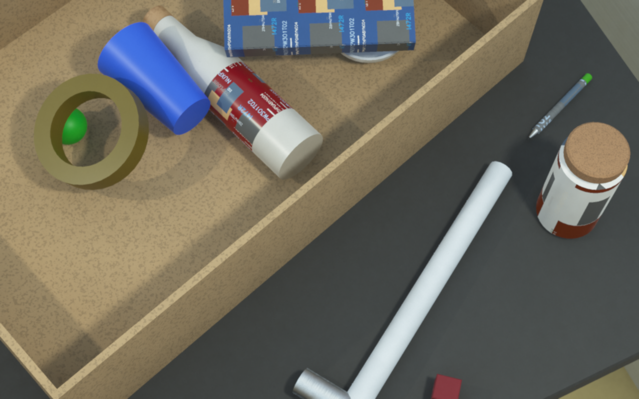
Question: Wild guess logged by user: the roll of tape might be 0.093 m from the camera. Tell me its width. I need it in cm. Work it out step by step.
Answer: Distance from the camera ≈ 105.4 cm
Endpoints: (44, 100), (137, 164)
Size in pixels = √((137 - 44)² + (164 - 100)²) = 113 px
Focal length ≈ 1080 px
Physical size = distance from the camera · size in pixels / focal length = 105.4 · 113 / 1080 = 11.0 cm
